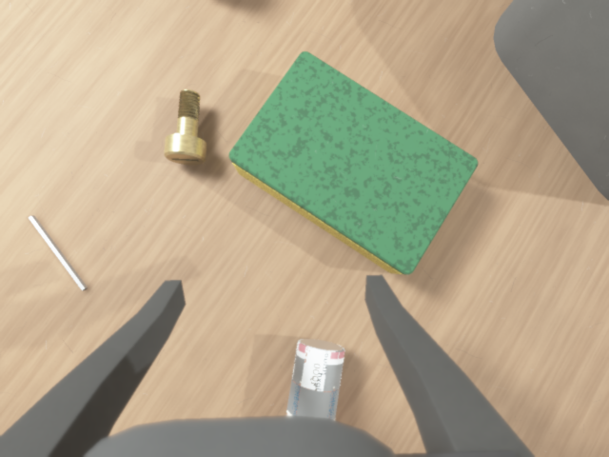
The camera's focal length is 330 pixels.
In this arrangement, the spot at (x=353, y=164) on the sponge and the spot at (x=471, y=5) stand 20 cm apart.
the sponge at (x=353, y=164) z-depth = 23 cm
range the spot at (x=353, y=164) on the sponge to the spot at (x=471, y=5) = 20 cm
